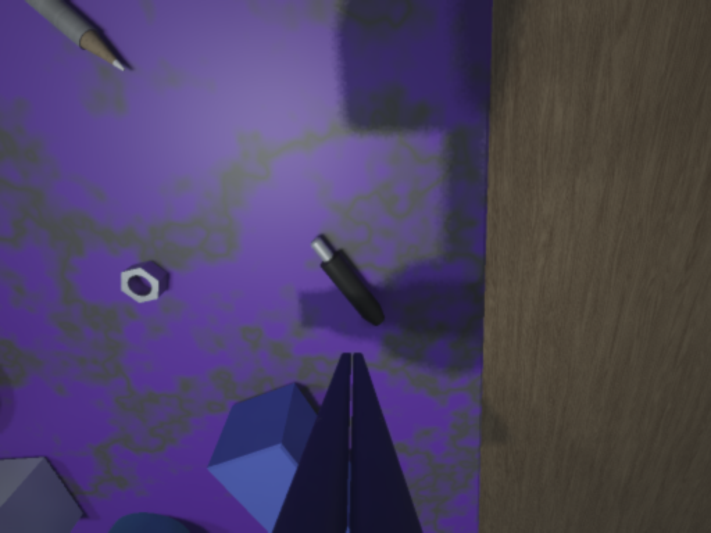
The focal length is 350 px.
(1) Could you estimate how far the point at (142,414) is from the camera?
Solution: 20.3 centimetres
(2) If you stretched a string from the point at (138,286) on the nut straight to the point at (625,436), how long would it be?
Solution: 189.3 centimetres
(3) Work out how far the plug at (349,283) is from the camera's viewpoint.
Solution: 15.5 centimetres
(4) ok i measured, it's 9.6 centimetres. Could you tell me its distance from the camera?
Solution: 9.6 centimetres
